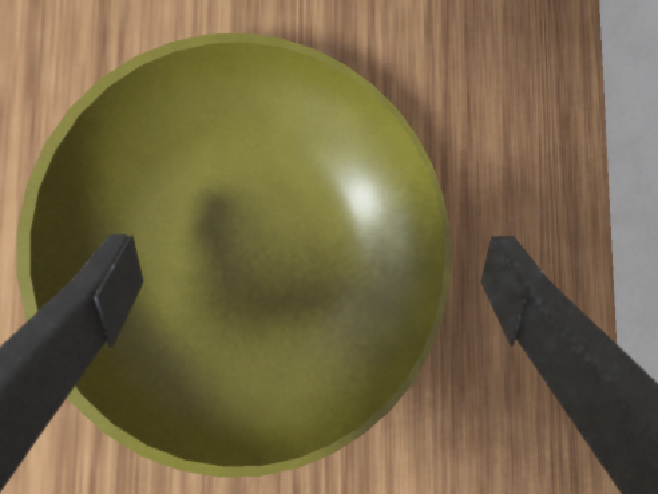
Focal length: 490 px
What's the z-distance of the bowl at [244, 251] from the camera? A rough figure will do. 18 centimeters.
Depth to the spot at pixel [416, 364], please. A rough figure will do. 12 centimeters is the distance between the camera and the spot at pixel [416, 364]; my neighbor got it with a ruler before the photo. 12 centimeters.
